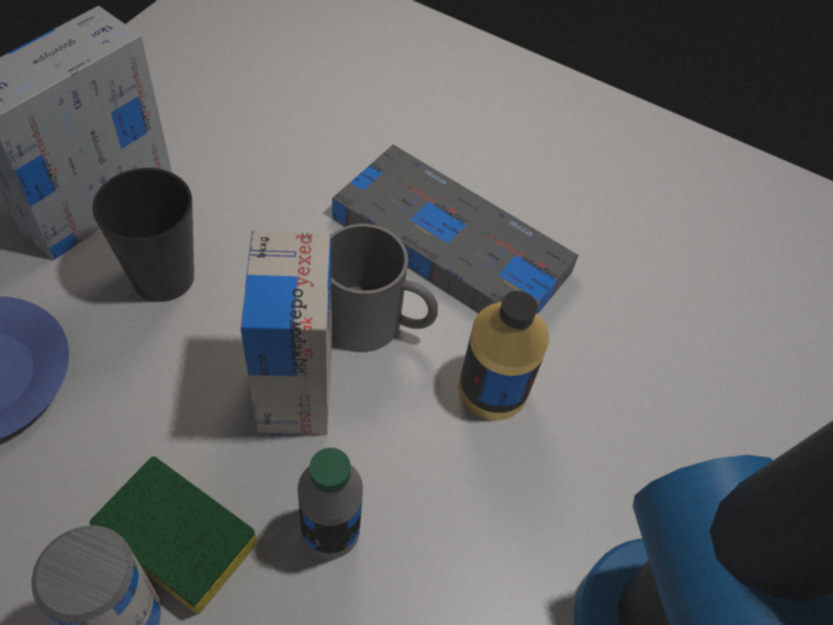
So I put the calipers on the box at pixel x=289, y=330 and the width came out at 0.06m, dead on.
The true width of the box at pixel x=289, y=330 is 0.06m.
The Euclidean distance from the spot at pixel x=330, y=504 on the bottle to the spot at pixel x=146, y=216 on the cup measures 0.33m.
